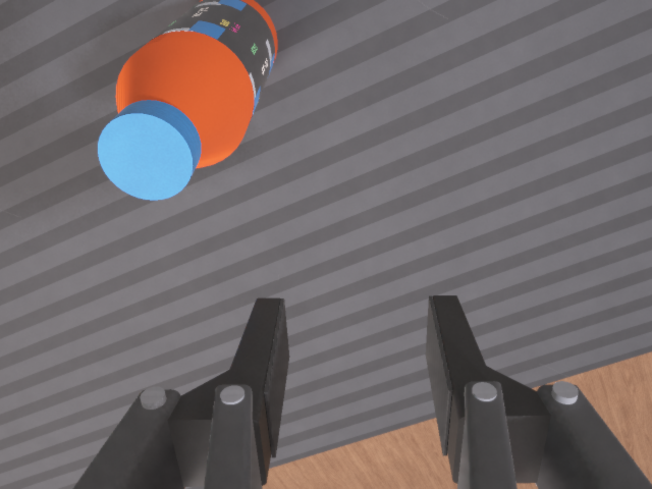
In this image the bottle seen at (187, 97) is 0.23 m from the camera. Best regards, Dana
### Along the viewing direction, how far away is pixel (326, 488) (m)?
2.003

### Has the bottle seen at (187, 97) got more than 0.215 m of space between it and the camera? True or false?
True.

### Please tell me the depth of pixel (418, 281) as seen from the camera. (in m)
0.467

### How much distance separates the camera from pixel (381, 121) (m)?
0.397

